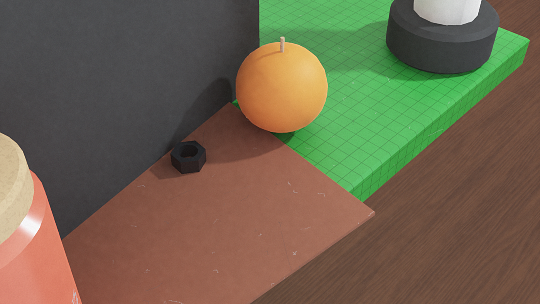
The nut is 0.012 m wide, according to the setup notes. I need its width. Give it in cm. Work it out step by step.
Real size ≈ 1.2 cm, as given
Answer: 1.2 cm
